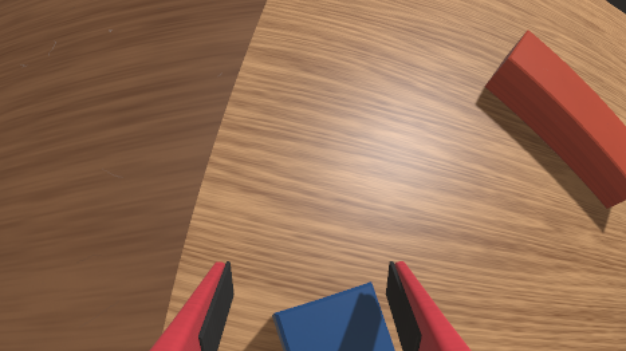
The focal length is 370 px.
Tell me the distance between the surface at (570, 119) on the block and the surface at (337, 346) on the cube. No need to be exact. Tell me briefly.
Close to 17 cm.
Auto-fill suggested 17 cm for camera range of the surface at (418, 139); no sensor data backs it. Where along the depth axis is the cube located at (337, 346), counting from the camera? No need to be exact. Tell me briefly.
11 cm from the camera.
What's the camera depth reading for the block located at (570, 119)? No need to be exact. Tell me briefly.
It's 17 cm away.
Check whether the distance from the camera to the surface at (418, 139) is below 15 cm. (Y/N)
N
